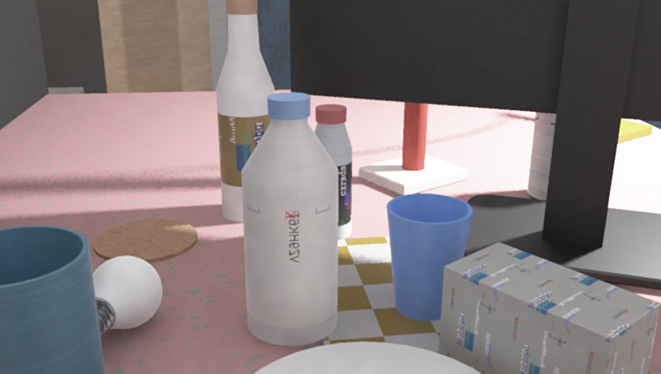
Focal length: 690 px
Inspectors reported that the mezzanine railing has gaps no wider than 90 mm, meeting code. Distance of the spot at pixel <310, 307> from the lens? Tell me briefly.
The depth of the spot at pixel <310, 307> is 496 mm.
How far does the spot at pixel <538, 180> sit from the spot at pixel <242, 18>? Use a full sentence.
The Euclidean distance from the spot at pixel <242, 18> to the spot at pixel <538, 180> measures 376 mm.
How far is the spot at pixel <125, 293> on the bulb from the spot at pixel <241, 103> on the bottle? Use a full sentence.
The segment joining the spot at pixel <125, 293> on the bulb and the spot at pixel <241, 103> on the bottle has a length of 254 mm.
